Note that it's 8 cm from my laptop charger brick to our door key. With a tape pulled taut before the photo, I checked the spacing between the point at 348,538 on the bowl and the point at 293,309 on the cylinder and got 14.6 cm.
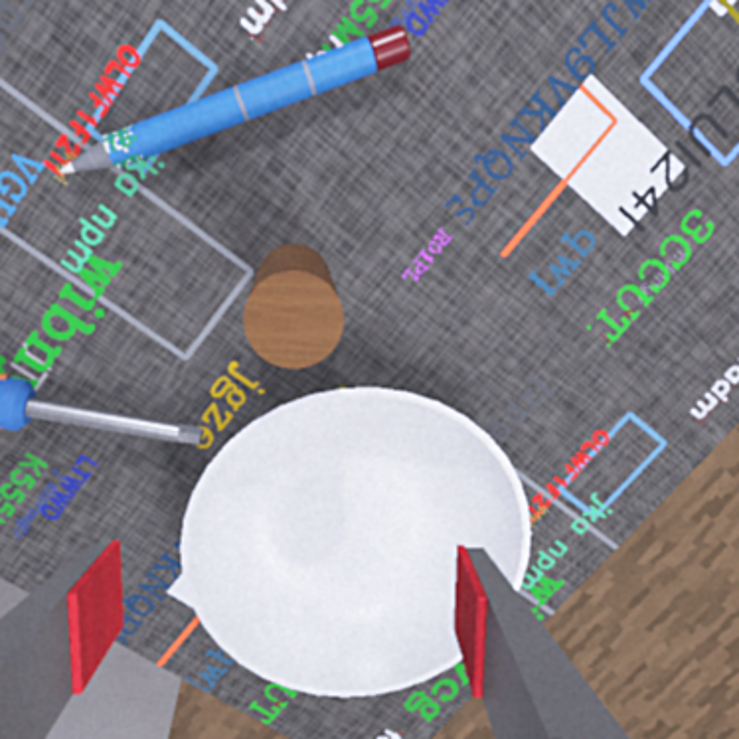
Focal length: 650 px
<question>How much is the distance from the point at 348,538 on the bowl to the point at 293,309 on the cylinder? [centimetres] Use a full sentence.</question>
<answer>From the point at 348,538 on the bowl to the point at 293,309 on the cylinder it is 14.6 cm.</answer>
